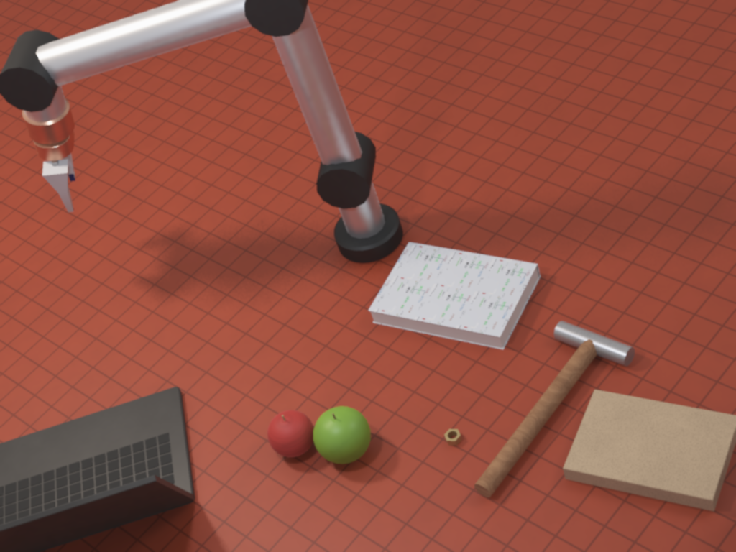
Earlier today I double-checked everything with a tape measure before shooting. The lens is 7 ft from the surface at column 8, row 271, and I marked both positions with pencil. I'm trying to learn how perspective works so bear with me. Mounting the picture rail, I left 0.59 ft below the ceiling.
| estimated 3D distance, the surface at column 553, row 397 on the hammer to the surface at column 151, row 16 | 2 ft |
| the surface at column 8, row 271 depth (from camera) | 7 ft |
